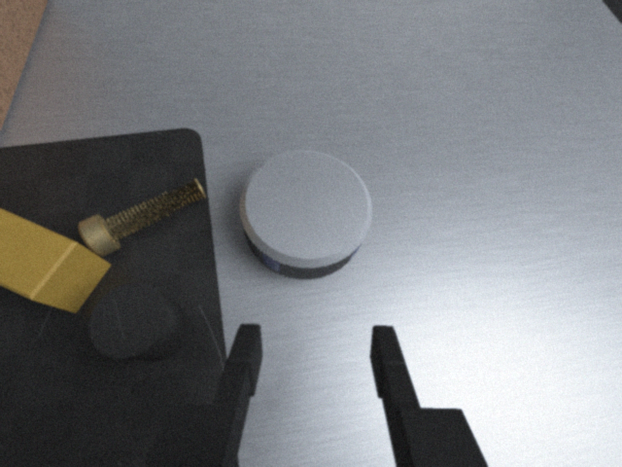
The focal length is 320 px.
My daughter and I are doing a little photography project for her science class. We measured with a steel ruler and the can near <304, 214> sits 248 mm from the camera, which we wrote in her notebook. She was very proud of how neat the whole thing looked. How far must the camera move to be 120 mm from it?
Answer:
128 mm
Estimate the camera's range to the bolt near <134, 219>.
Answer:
roughly 256 mm
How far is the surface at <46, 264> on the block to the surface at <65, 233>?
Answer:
roughly 73 mm
